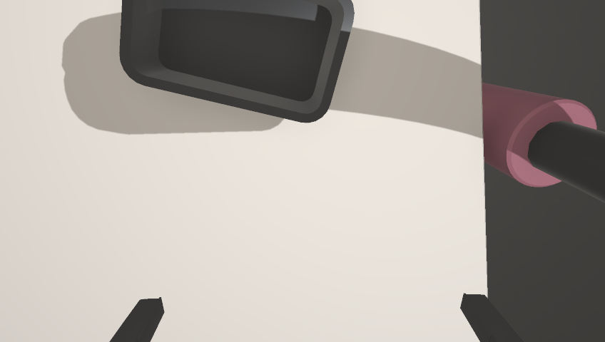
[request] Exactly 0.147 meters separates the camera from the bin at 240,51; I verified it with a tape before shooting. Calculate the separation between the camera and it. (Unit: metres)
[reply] 0.147 meters
